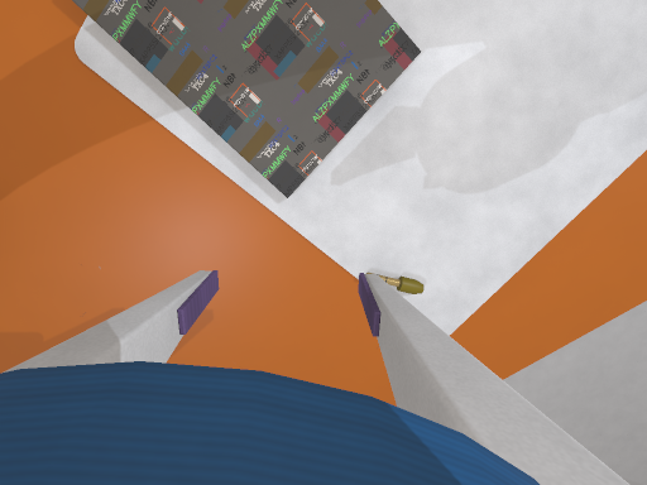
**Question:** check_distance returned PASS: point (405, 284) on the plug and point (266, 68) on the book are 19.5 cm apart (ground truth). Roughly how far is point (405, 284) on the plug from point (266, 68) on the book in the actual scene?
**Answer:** 19.5 cm

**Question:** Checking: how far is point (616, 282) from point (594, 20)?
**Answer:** Approximately 21.2 cm

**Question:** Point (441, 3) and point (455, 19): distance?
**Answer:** Approximately 1.5 cm

